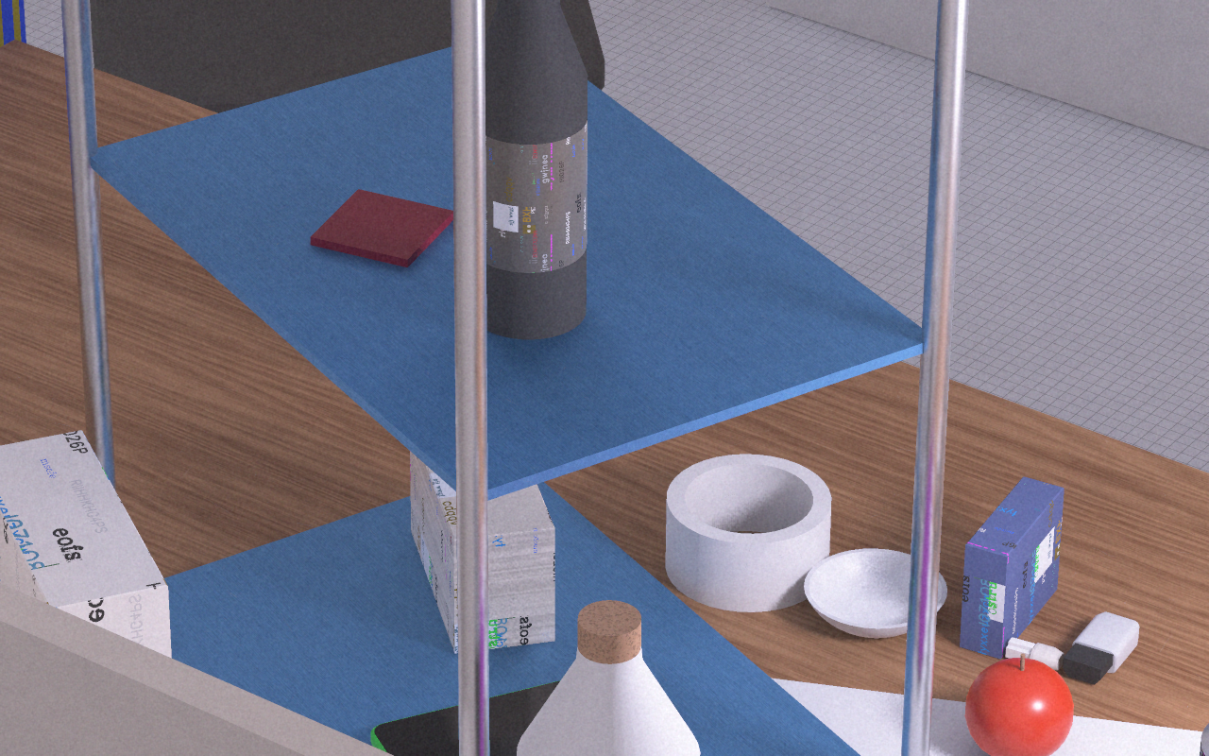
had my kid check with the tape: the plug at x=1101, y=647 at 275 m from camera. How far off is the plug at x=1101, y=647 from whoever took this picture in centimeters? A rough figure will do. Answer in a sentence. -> Roughly 275 centimeters. The 275 m figure must have the wrong number or unit.
